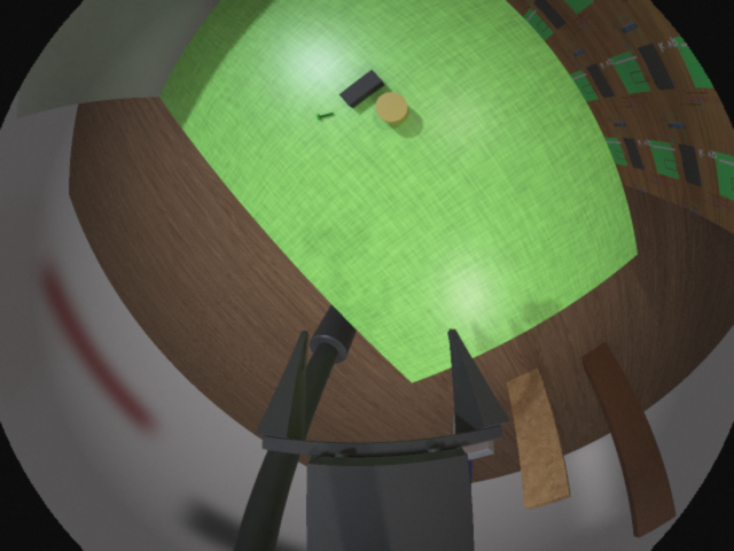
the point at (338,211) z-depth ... 0.391 m.
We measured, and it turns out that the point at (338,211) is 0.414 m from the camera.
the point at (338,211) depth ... 0.414 m.
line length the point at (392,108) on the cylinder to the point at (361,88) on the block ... 0.062 m.
